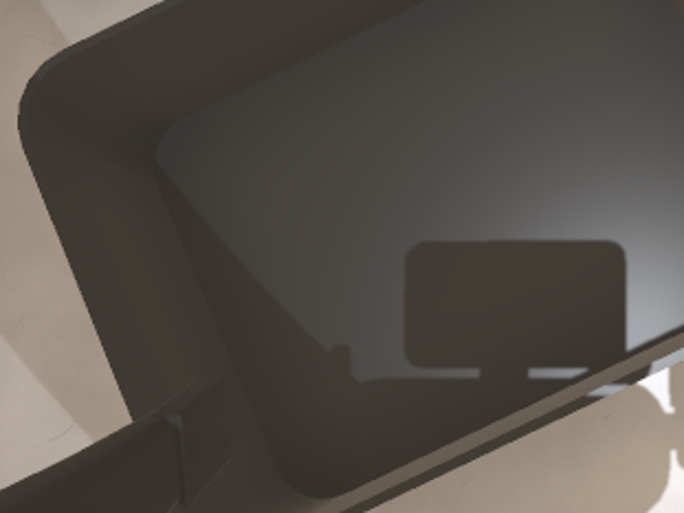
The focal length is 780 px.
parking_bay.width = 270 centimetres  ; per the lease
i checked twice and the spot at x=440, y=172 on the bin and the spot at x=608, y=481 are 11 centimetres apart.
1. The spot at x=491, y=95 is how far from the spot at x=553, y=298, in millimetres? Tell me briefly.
I get 68 mm.
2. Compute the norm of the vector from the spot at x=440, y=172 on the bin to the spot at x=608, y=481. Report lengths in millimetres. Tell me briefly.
No need to estimate: it's 110 mm.
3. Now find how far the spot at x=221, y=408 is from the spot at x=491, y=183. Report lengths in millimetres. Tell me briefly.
Straight line: 140 mm.
